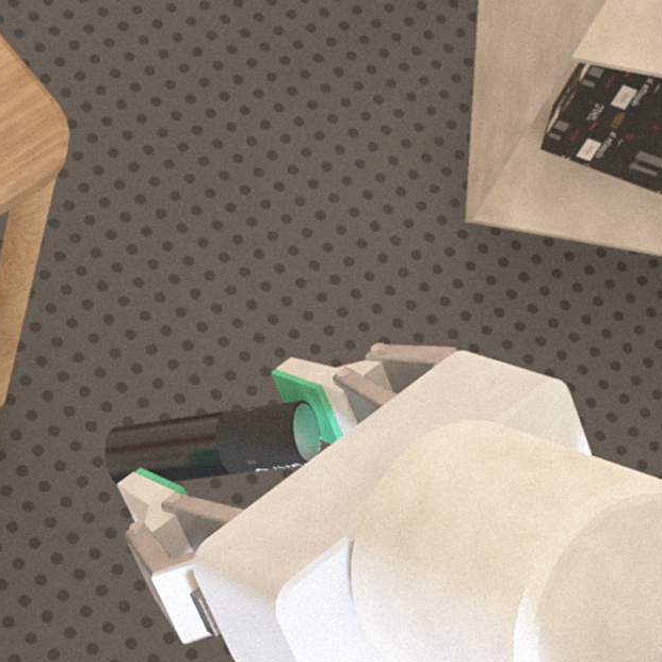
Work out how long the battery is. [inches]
2.9 inches
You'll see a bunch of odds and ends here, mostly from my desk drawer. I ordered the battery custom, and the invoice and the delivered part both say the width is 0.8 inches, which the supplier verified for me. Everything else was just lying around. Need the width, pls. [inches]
0.8 inches
